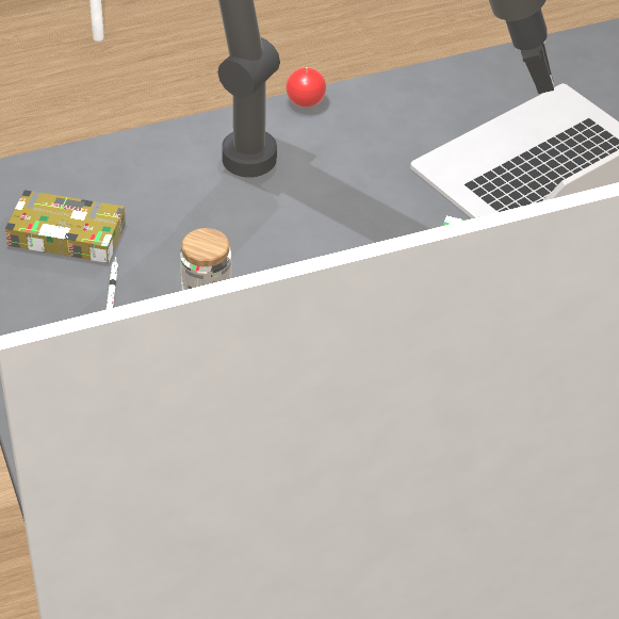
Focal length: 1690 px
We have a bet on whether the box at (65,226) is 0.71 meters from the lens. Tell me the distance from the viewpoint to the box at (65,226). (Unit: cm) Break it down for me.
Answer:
Physical size ≈ 16.8 cm
Opposite edges: (10, 217), (120, 235)
Size in the image = √((120 − 10)² + (235 − 217)²) = 111 px
Distance from the camera = focal length × physical size / size in the image = 1690 × 16.8 / 111 = 255.8 cm
